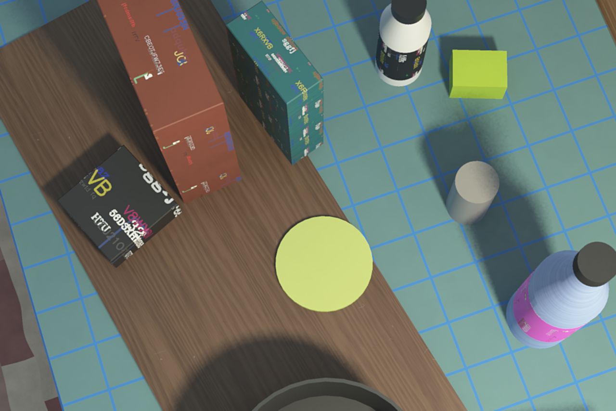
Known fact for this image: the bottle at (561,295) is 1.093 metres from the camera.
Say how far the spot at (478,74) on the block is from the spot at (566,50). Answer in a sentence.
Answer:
Going straight from the spot at (478,74) on the block to the spot at (566,50) covers 0.13 metres.
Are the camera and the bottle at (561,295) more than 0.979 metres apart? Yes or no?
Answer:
Yes.
